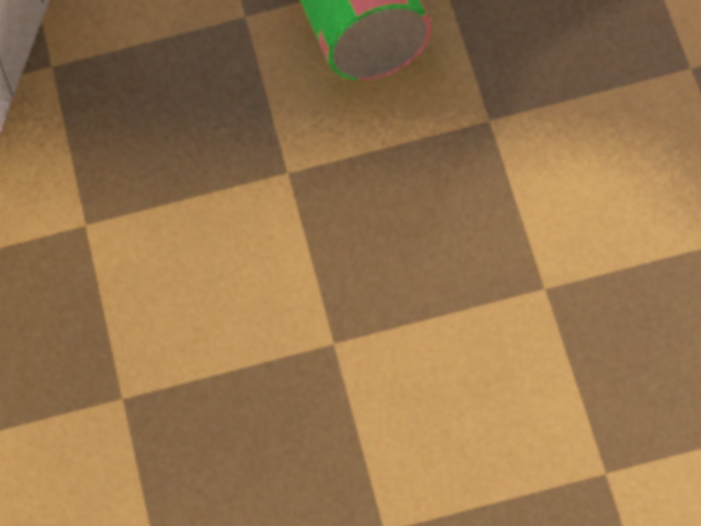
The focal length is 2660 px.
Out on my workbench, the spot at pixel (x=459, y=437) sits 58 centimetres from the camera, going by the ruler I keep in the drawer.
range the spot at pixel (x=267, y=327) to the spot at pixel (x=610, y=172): 8.7 centimetres.
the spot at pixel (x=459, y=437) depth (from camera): 58 centimetres.
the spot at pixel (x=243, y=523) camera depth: 57.5 centimetres.
